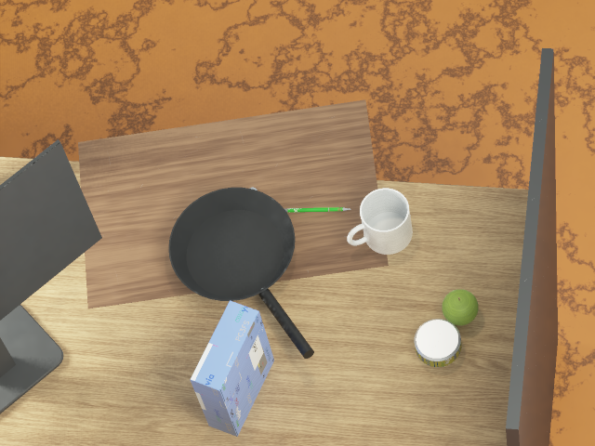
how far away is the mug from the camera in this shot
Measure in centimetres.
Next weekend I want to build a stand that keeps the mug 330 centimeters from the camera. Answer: 394 centimeters
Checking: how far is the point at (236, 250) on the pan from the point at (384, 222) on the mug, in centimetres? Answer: 28 centimeters
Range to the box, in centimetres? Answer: 362 centimeters
